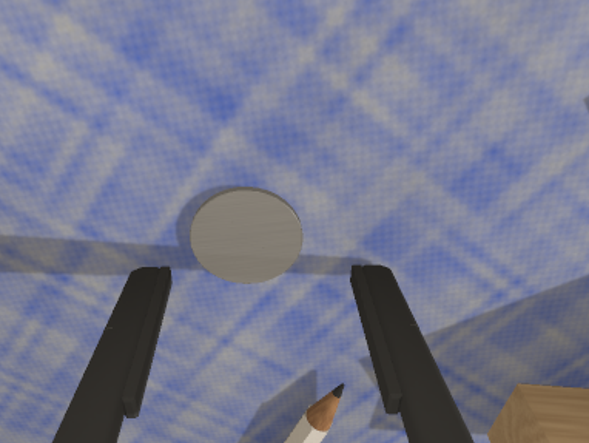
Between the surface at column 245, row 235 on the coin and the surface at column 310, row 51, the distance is 0.038 m.
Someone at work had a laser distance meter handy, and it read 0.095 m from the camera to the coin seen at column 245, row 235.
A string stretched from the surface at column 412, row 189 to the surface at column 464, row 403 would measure 0.071 m.
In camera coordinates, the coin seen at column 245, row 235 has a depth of 0.095 m.
